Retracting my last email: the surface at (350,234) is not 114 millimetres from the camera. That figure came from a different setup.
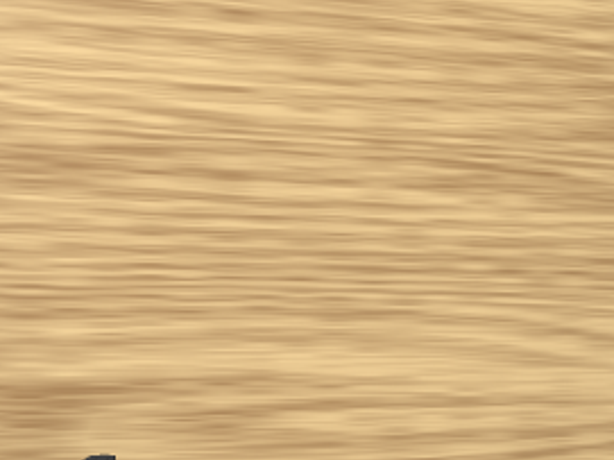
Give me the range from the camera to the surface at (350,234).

roughly 150 millimetres

